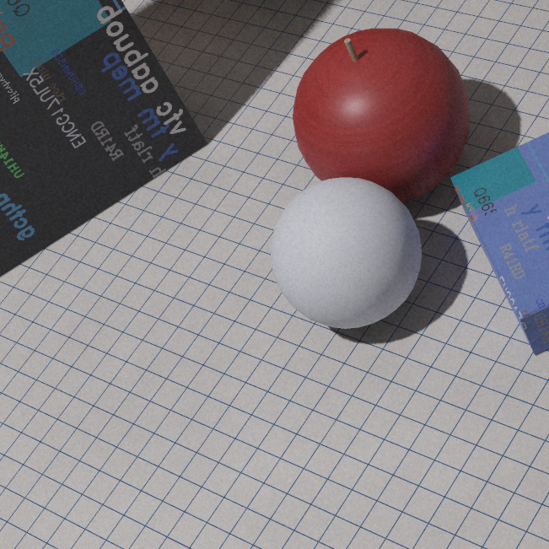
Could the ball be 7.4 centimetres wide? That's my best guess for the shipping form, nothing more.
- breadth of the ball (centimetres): 5.5
